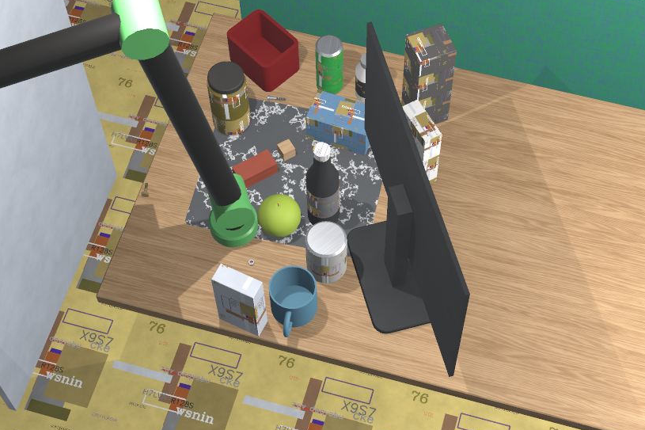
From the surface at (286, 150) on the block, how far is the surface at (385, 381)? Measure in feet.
3 feet
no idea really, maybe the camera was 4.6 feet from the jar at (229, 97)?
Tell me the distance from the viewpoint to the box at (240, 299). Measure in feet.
7.1 feet
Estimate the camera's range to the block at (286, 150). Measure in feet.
8 feet
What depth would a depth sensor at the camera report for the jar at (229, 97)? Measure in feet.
7.7 feet
